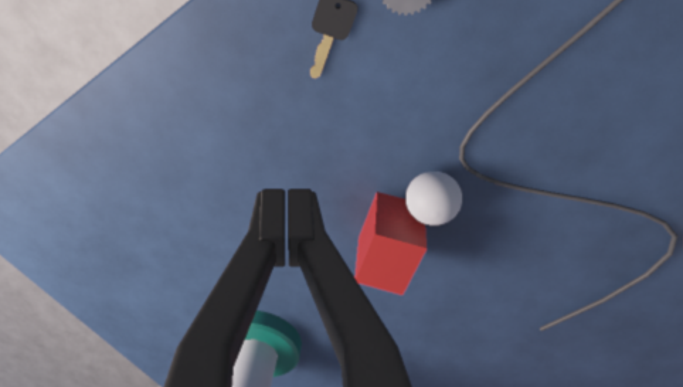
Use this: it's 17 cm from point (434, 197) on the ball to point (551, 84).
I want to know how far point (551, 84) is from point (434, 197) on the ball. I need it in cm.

17

